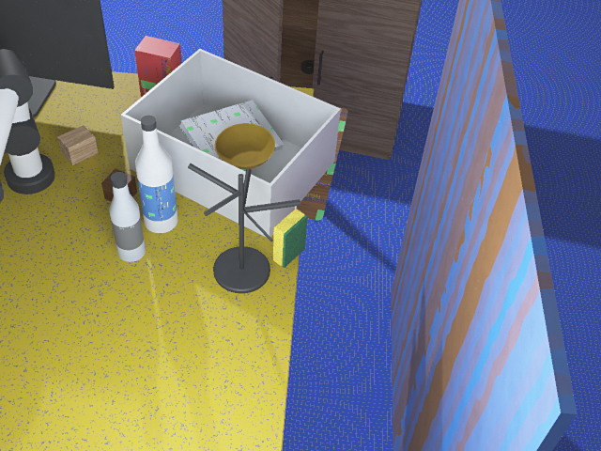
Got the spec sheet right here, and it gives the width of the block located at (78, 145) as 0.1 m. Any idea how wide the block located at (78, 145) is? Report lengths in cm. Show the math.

Physical size ≈ 10.0 cm (from the question)
No estimate is needed, so the answer is 10.0 cm.
